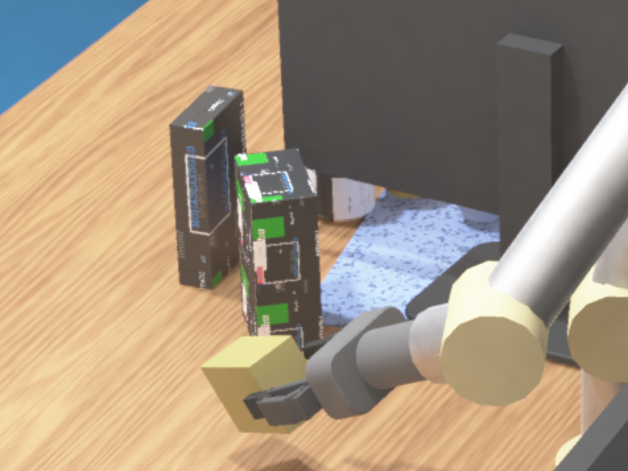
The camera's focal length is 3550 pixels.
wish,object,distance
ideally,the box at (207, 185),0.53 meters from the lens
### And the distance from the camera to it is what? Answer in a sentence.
It's about 3.34 meters away.

